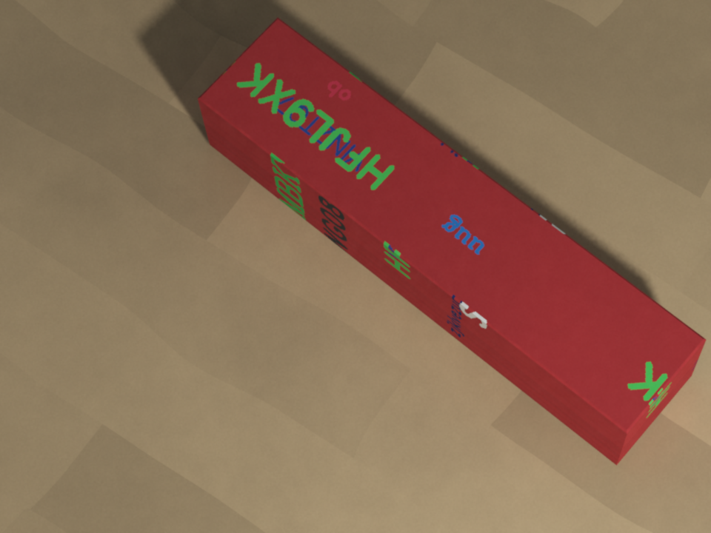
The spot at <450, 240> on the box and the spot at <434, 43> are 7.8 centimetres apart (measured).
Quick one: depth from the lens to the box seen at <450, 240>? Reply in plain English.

The camera is 46.4 centimetres from the box seen at <450, 240>.

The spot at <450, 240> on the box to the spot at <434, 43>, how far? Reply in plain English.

7.8 centimetres

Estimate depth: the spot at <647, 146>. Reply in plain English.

Depth: 50.3 centimetres.

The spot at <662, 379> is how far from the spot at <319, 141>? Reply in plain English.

It comes to 10.7 centimetres.

